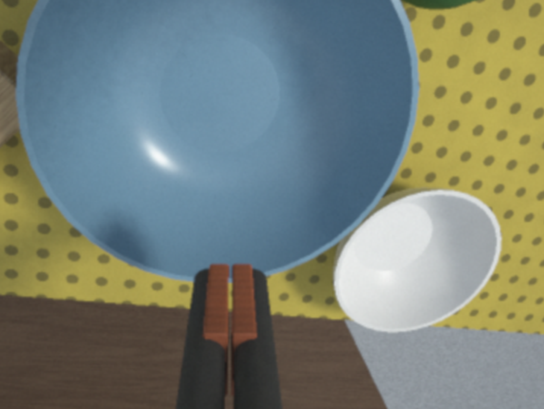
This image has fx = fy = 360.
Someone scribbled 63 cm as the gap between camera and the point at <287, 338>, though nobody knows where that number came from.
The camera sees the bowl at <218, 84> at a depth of 19.8 cm.
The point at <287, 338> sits 75.9 cm from the camera.
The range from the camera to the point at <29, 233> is 22.6 cm.
